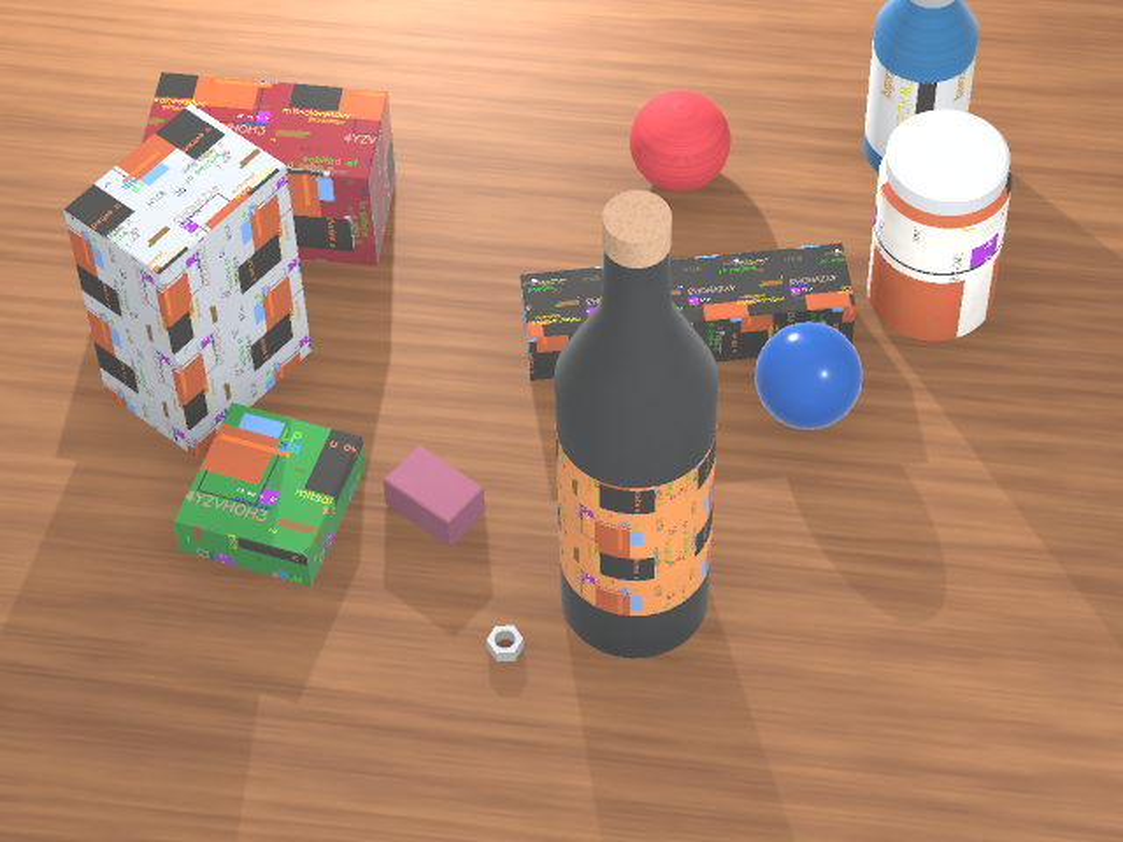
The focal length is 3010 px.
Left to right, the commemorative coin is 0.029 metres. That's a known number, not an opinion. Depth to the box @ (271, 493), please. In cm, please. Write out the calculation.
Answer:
Physical span ≈ 7.9 cm
Opposite edges: (196, 473), (343, 513)
Span in the image = √((343 - 196)² + (513 - 473)²) = 152 px
Distance = focal length · physical span / span in the image = 3010 · 7.9 / 152 = 156.4 cm
